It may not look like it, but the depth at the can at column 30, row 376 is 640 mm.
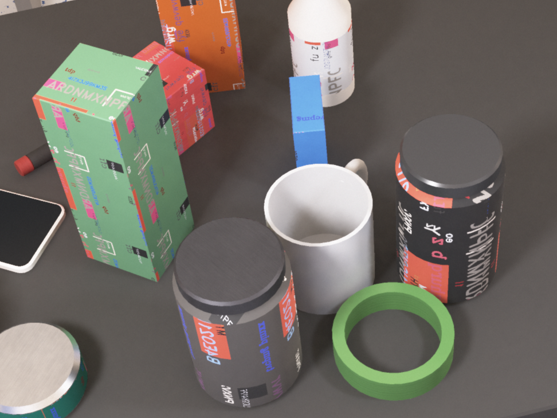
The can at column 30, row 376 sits 640 mm from the camera.
